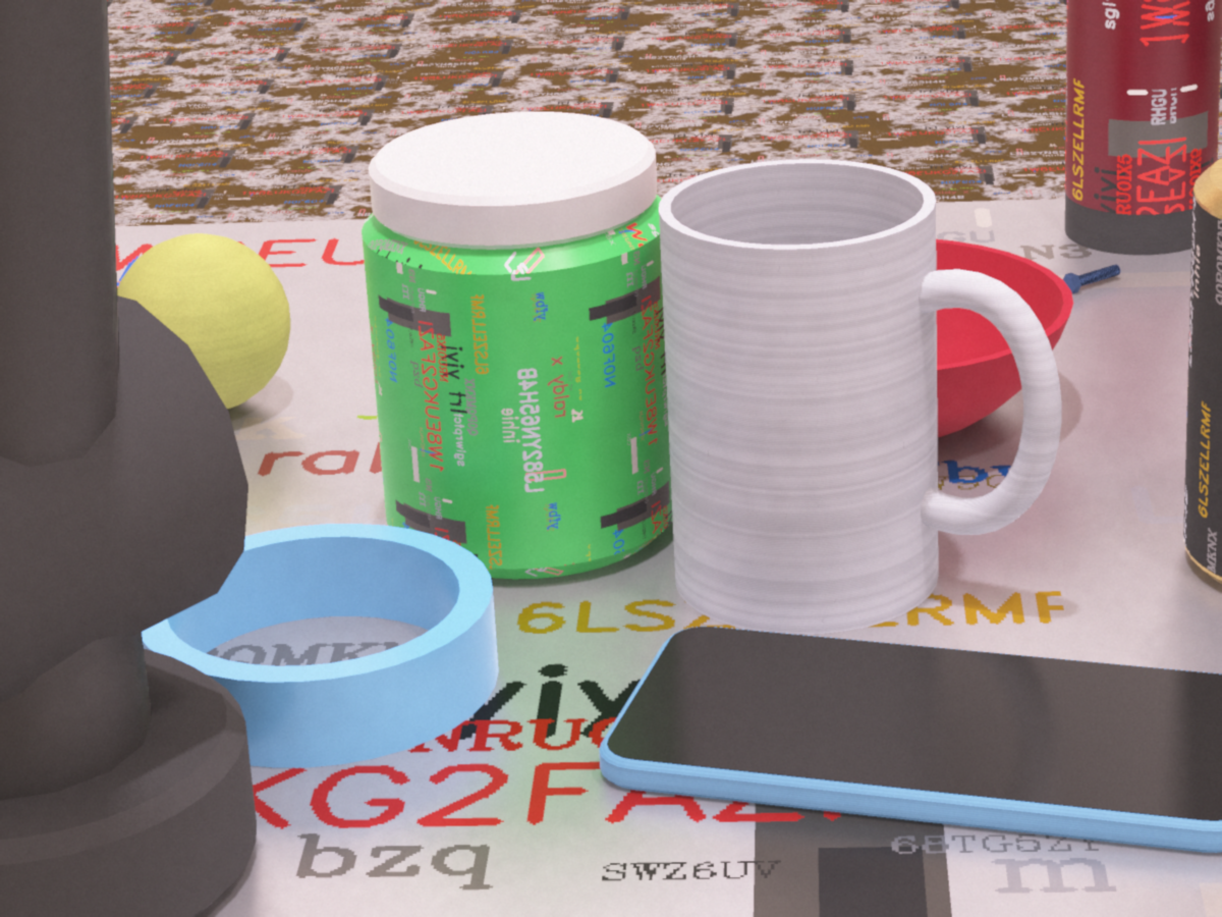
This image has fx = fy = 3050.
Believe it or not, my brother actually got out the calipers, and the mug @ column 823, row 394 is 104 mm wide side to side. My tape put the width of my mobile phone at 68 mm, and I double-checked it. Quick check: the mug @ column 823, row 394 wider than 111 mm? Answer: no
